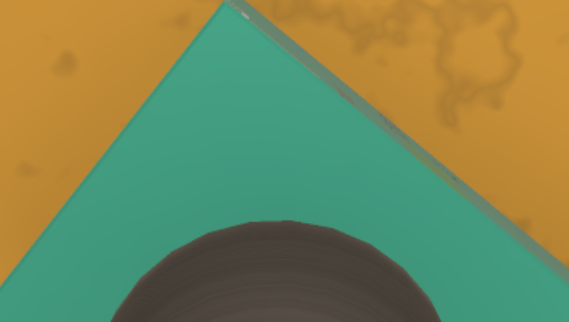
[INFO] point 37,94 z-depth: 26.6 centimeters
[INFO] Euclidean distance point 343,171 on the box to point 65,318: 6.6 centimeters
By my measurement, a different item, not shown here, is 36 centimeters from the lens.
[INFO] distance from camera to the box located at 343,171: 20.4 centimeters
